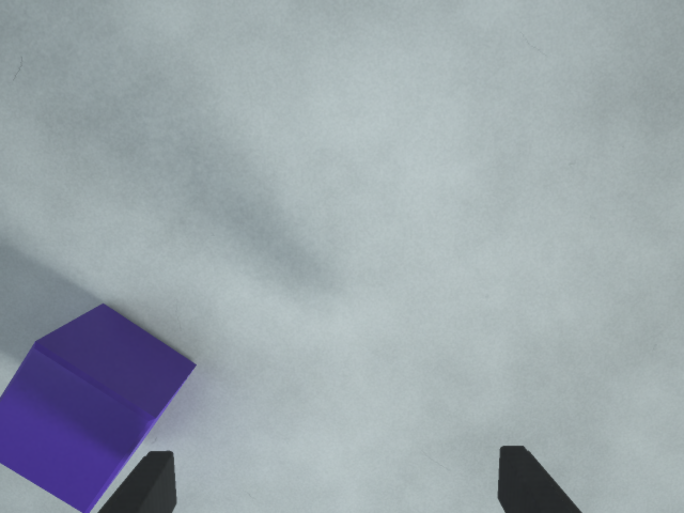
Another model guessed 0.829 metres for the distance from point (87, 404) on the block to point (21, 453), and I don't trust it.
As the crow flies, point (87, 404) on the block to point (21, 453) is 0.022 metres.
